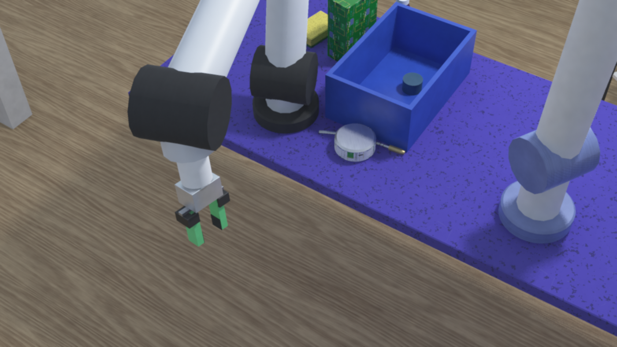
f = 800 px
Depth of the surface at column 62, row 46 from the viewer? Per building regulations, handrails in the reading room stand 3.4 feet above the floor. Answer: approx. 9.9 feet
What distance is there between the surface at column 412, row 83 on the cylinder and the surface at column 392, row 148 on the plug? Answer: approx. 0.6 feet
